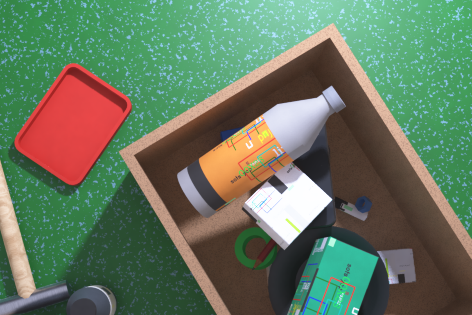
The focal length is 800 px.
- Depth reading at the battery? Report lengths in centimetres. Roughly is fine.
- 109 cm.
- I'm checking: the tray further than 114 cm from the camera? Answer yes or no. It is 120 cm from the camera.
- Yes.
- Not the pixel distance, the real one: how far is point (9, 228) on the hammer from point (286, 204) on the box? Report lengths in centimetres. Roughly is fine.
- 41 cm.
